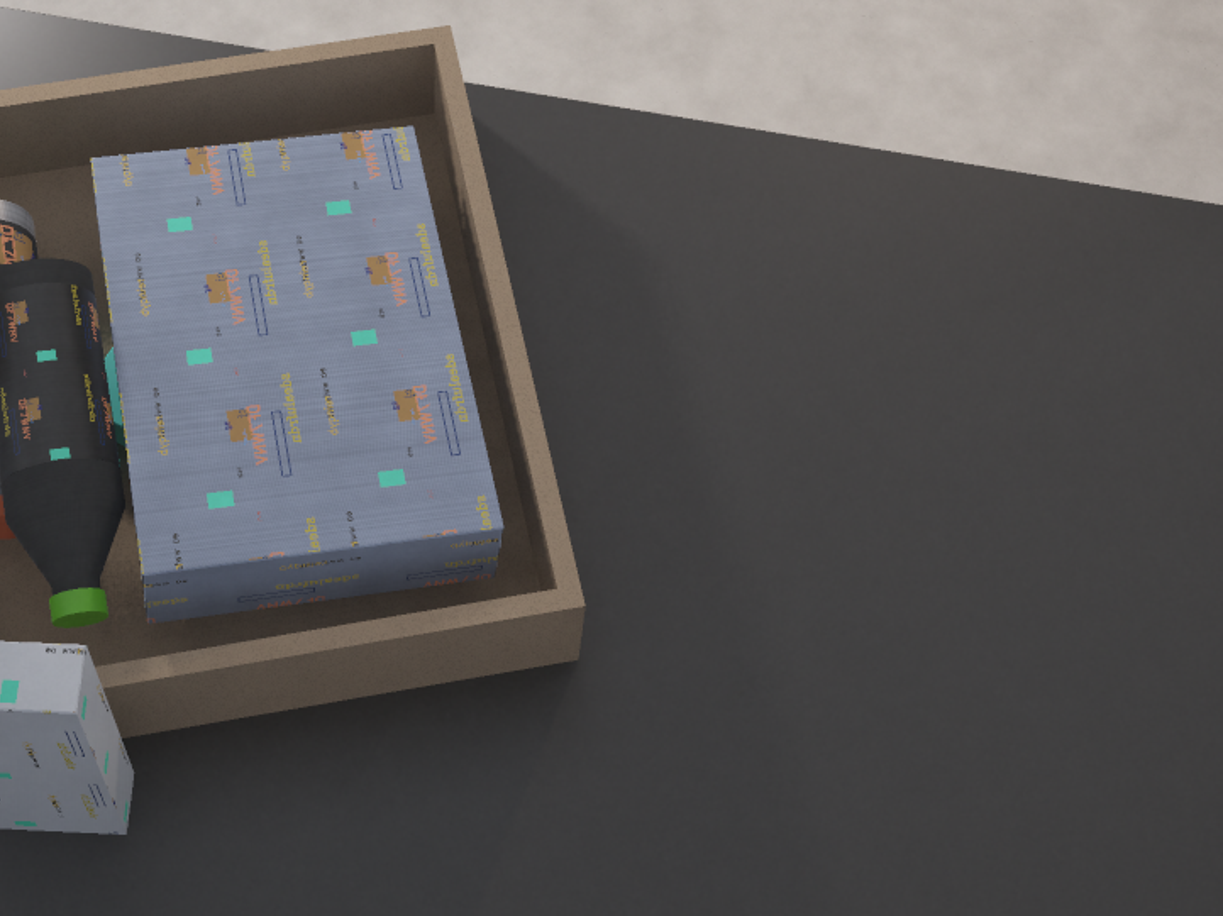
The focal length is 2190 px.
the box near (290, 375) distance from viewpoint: 122.6cm.
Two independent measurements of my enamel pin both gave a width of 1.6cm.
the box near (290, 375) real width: 19.4cm.
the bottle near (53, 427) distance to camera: 117.7cm.
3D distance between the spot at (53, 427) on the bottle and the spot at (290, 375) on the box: 13.6cm.
